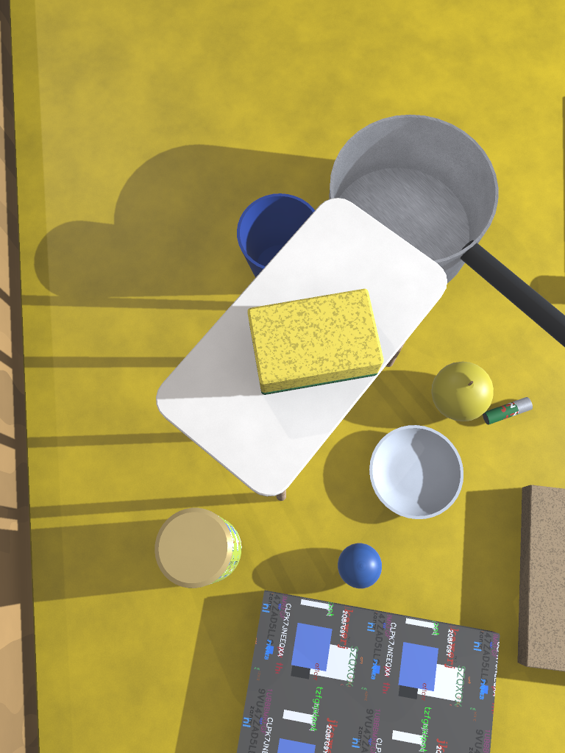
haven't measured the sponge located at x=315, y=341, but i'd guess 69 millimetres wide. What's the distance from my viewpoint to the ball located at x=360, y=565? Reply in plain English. The z-distance from the camera to the ball located at x=360, y=565 is 640 millimetres.
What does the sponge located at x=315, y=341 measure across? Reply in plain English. The span of the sponge located at x=315, y=341 from edge to edge is 64 millimetres.
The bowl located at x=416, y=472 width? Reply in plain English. Edge to edge, the bowl located at x=416, y=472 spans 94 millimetres.
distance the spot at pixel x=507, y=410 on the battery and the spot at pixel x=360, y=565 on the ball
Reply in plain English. The spot at pixel x=507, y=410 on the battery and the spot at pixel x=360, y=565 on the ball are 226 millimetres apart.
